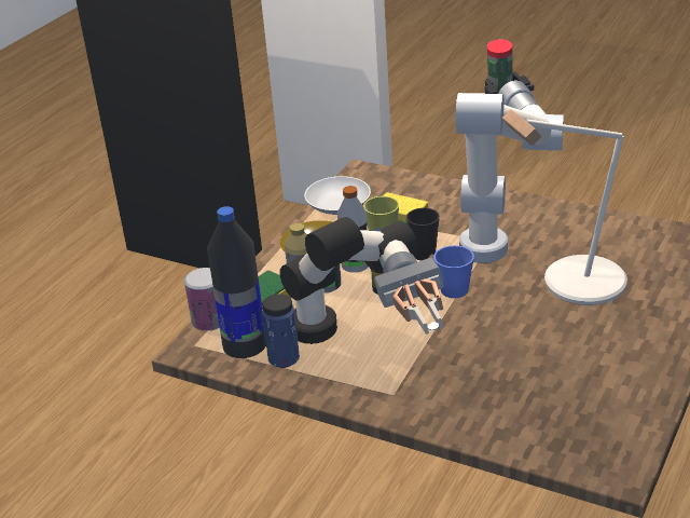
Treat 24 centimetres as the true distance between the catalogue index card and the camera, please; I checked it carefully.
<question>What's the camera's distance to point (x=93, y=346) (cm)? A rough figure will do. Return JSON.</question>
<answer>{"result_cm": 359}</answer>
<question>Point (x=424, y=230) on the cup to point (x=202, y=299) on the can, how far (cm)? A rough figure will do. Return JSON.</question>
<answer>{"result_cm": 50}</answer>
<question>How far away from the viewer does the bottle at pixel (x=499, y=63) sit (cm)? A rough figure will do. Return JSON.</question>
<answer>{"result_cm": 270}</answer>
